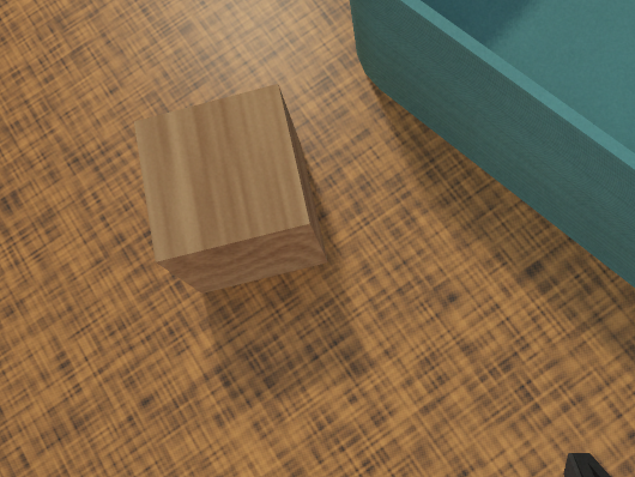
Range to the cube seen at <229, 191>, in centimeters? 20.5
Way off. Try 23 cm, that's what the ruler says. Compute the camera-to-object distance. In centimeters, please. 23
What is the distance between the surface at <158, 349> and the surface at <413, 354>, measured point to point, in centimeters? 10.3
